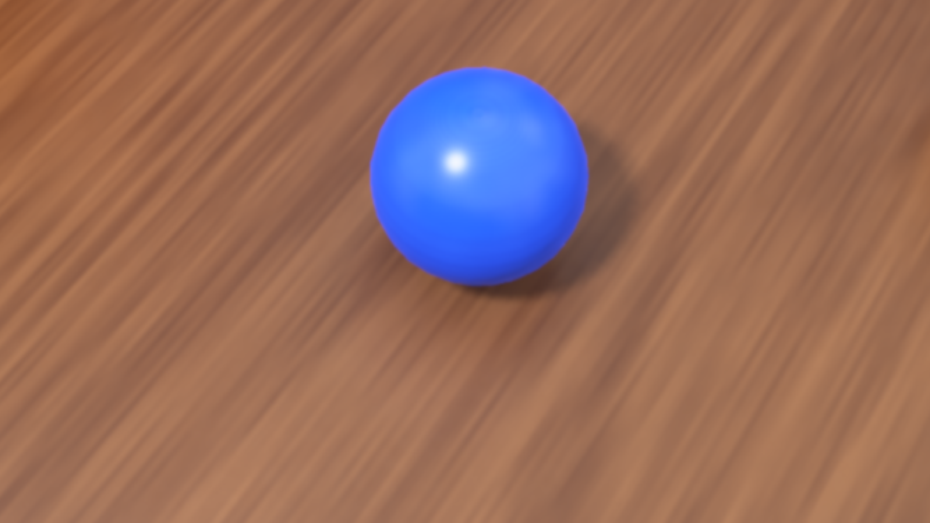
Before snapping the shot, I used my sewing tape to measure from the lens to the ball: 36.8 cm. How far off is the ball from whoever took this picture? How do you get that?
Distance ≈ 36.8 cm (your figure)
No estimate is needed, so the answer is 36.8 cm.
